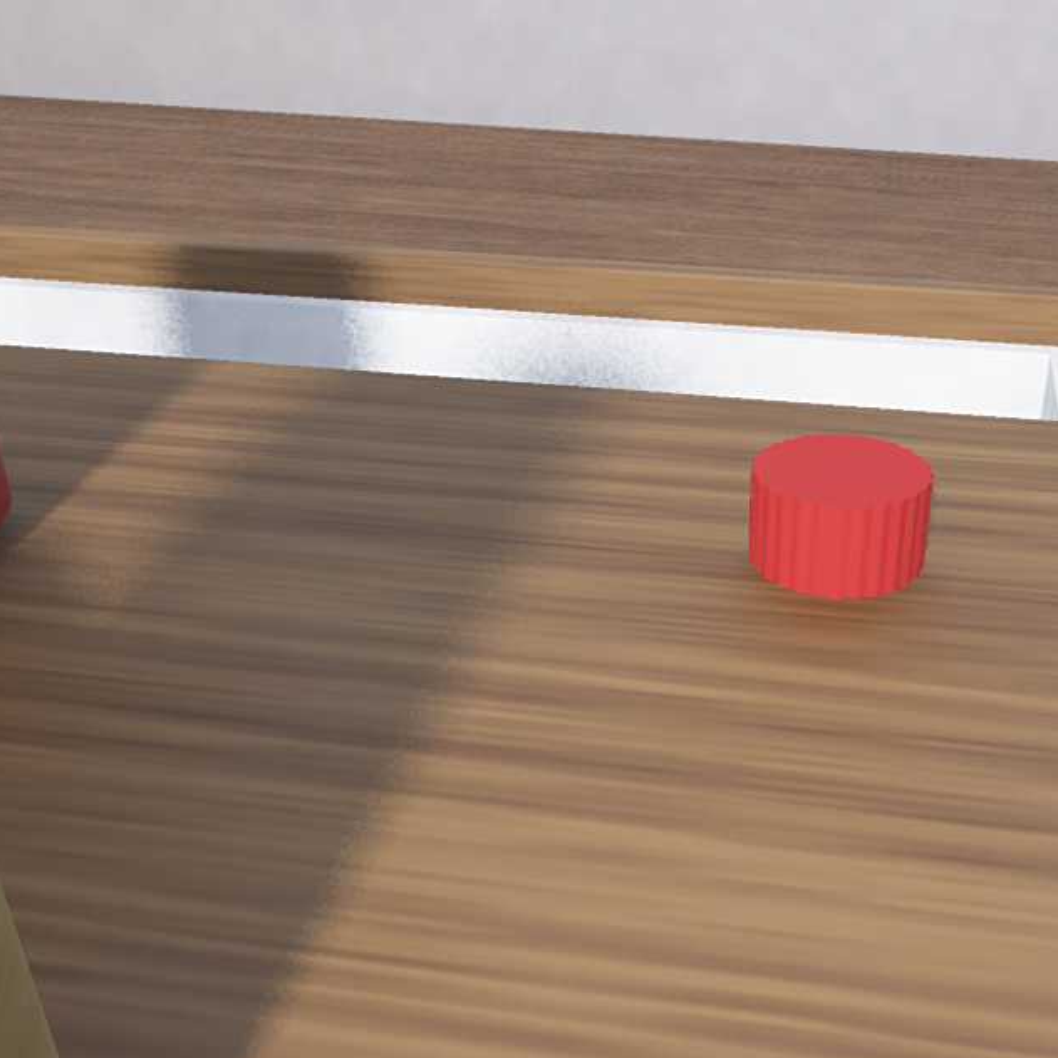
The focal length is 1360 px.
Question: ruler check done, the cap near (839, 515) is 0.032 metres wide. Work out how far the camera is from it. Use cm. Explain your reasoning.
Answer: Real size ≈ 3.2 cm (from the question)
Edge pixels: (750, 510), (927, 522)
Apparent size = √((927 - 750)² + (522 - 510)²) = 177 px
Depth = focal length × real size / apparent size = 1360 × 3.2 / 177 = 24.6 cm
